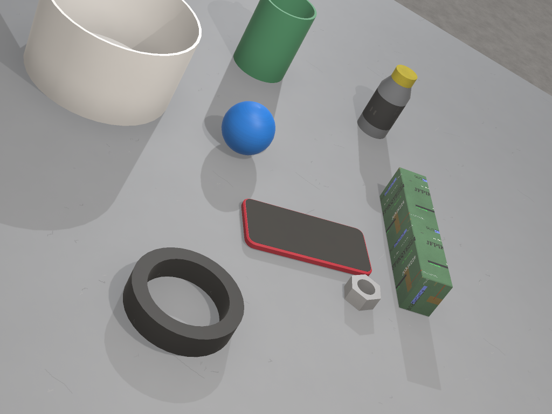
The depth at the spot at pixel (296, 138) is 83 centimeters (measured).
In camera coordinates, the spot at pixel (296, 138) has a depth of 83 centimeters.
